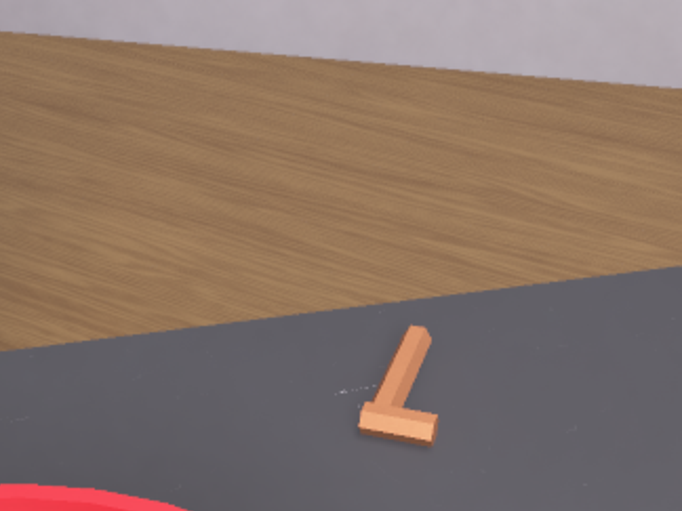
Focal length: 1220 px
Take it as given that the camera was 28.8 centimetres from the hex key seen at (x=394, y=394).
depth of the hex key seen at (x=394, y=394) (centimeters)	28.8
